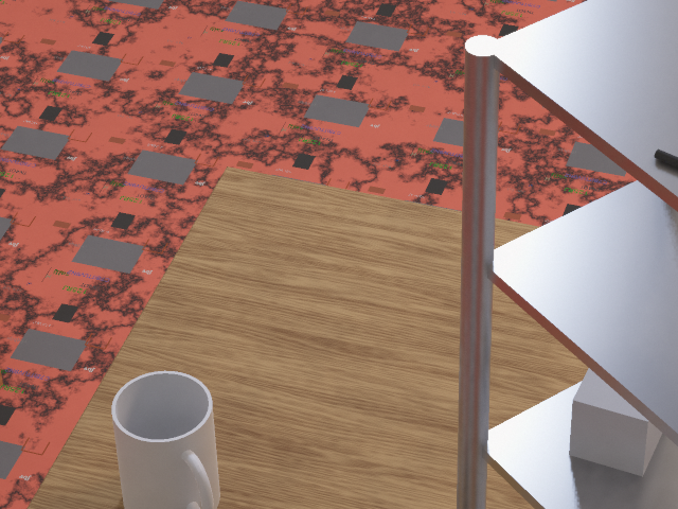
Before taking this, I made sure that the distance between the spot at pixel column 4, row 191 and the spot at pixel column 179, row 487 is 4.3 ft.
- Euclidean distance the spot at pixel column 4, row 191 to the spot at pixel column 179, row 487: 4.3 ft.
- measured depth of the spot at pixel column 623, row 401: 3.8 ft.
